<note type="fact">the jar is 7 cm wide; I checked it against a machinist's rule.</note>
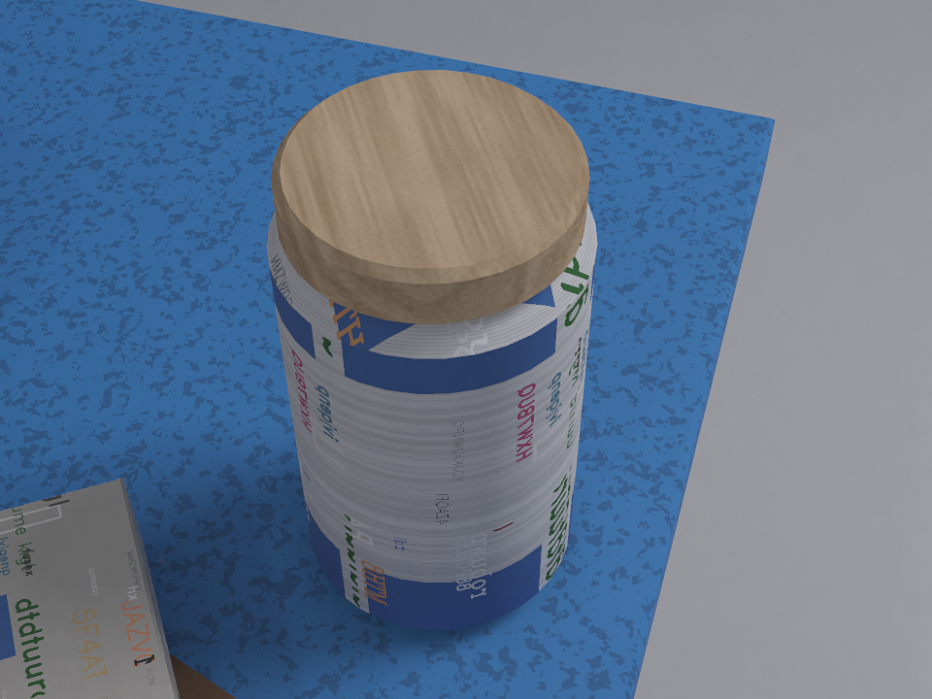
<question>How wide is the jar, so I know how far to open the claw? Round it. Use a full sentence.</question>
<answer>In reality, the jar is 7 cm wide.</answer>
